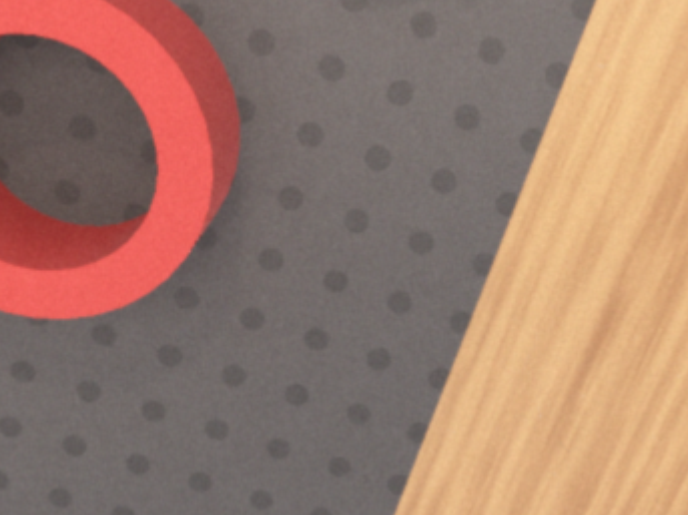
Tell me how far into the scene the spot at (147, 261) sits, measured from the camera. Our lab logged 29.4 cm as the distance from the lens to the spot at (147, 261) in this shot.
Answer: 29.4 cm
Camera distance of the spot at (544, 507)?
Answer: 35.2 cm
